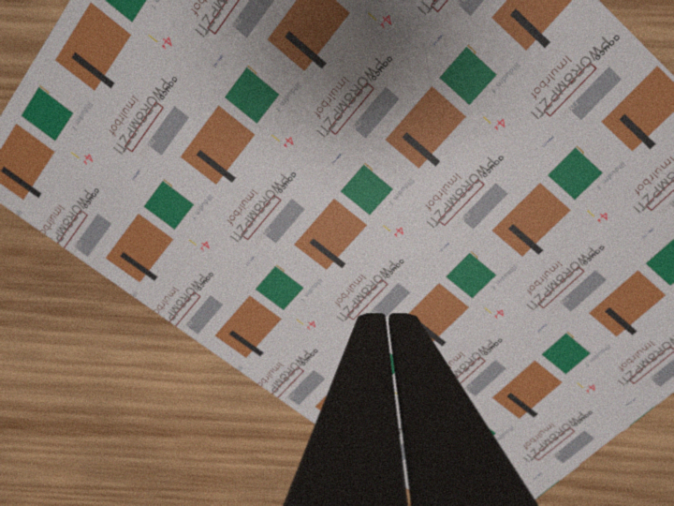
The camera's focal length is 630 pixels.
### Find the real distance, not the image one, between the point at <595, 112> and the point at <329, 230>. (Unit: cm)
11.3 cm

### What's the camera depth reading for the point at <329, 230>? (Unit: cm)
26 cm

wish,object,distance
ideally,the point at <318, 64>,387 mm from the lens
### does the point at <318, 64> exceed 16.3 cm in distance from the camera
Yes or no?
Yes

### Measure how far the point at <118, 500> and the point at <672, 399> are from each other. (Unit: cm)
27.5 cm

